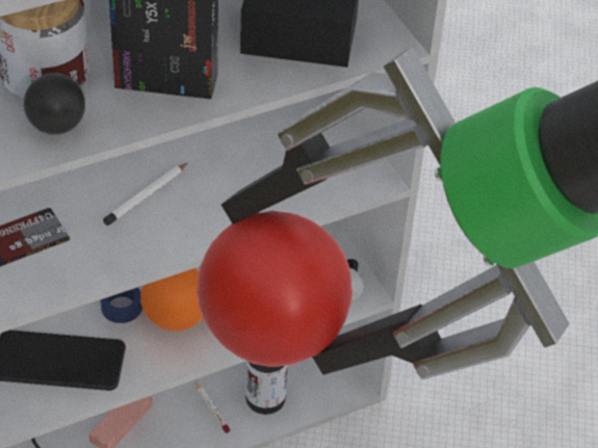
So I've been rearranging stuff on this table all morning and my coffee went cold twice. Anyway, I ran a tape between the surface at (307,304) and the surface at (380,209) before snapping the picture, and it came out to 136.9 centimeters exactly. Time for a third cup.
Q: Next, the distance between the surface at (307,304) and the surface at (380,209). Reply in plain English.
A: It's 136.9 centimeters.
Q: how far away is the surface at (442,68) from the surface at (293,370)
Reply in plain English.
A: It comes to 82.3 centimeters.
